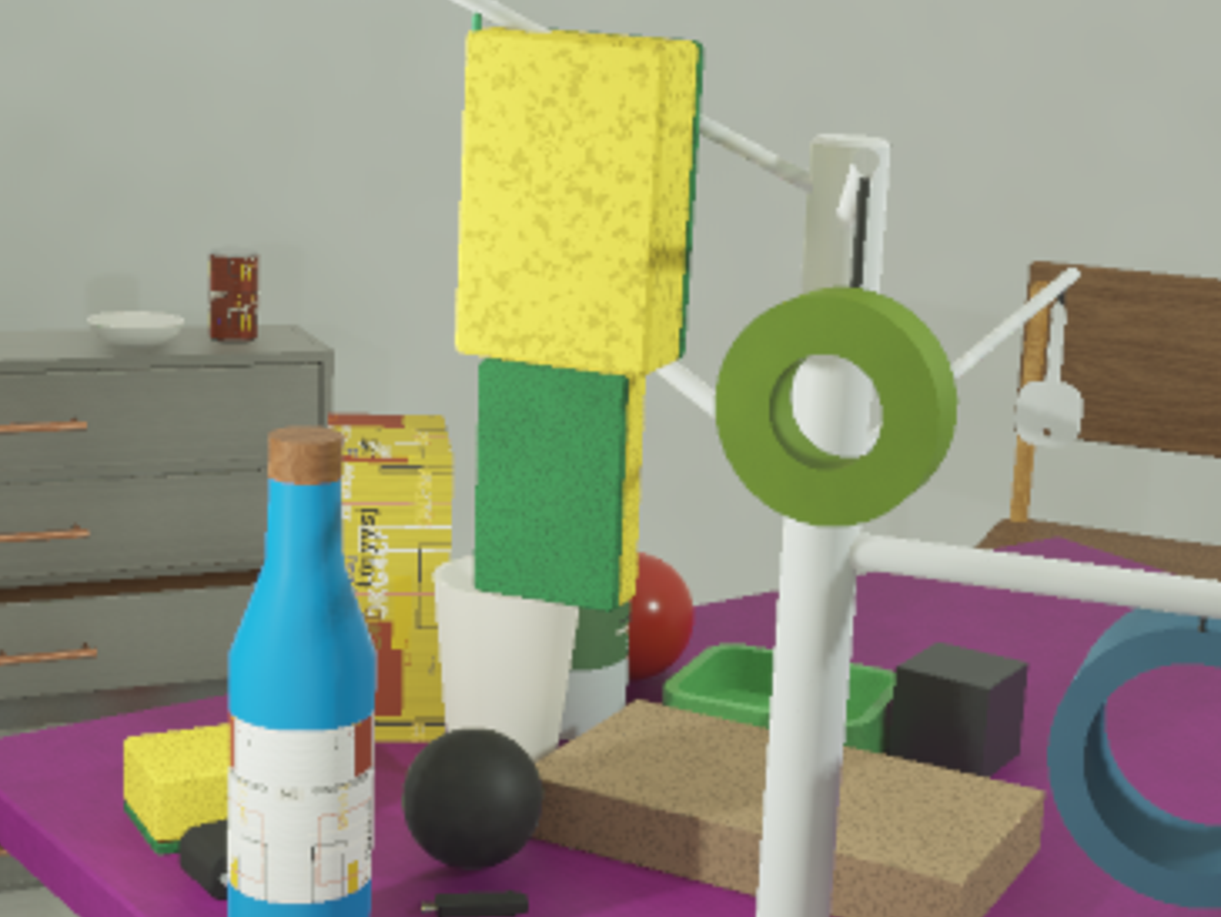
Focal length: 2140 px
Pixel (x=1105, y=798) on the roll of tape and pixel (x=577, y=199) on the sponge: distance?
28.6 cm
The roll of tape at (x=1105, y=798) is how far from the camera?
76.2 cm
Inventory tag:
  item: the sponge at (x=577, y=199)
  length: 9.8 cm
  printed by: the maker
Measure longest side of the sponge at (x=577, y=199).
9.8 cm
